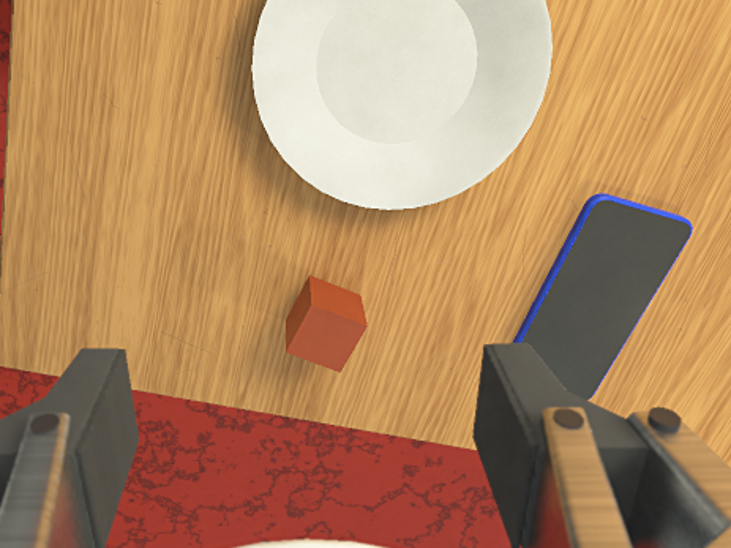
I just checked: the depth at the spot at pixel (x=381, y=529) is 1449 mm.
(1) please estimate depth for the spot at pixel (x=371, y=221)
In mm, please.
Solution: It's 367 mm away.
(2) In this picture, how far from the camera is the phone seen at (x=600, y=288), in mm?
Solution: That's 396 mm.
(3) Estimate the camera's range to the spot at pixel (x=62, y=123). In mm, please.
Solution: 319 mm.
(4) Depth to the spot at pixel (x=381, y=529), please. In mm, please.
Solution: 1449 mm from the camera.
